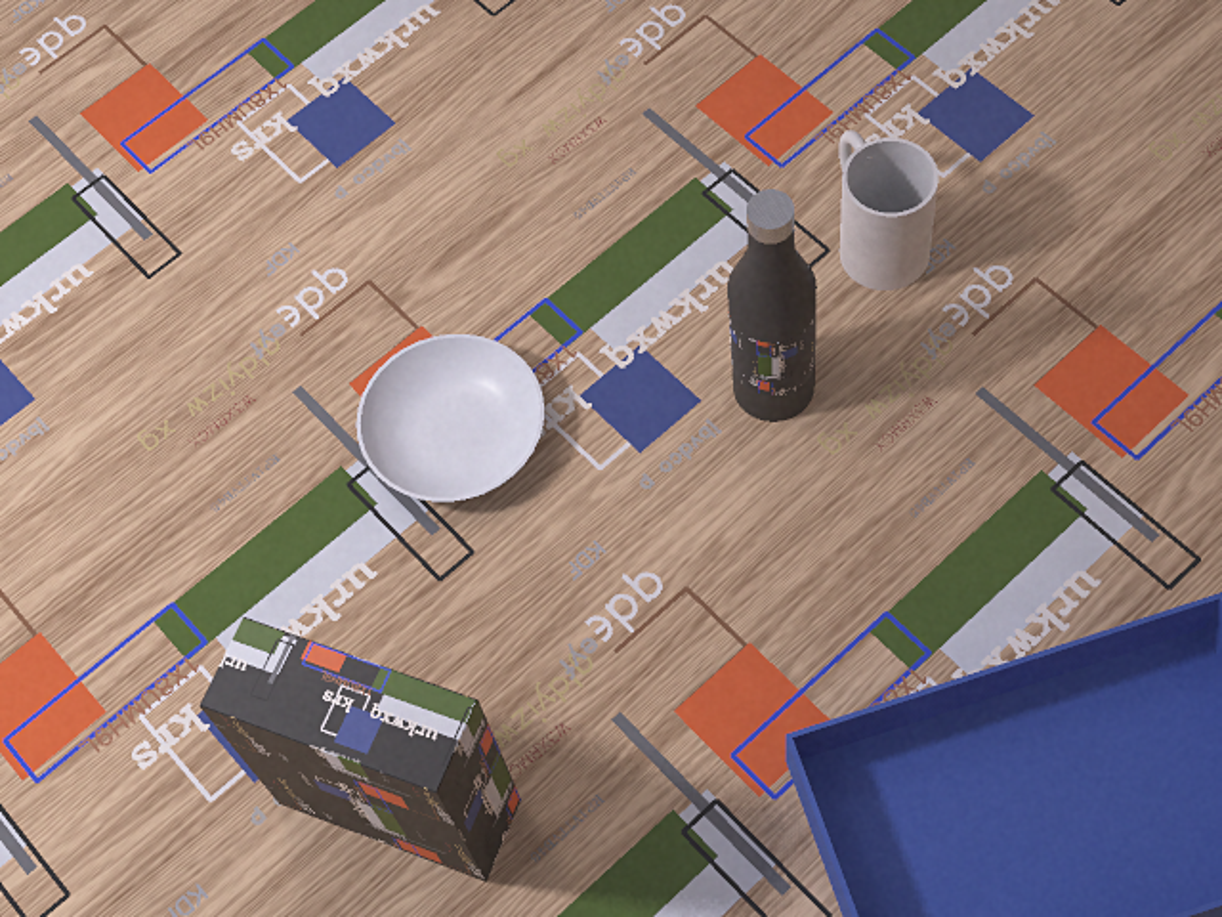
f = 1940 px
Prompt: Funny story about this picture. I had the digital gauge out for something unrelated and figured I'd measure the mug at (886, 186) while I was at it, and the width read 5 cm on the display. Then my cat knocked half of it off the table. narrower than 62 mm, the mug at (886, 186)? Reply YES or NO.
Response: YES

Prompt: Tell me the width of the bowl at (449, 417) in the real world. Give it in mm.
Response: 102

